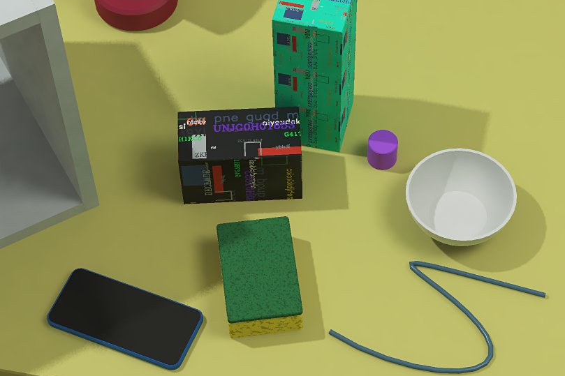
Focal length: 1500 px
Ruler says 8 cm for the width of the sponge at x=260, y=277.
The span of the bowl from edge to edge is 12 cm.
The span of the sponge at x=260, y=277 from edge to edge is 8 cm.
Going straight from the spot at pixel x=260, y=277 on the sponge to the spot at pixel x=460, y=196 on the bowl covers 26 cm.
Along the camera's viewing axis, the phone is 163 cm out.
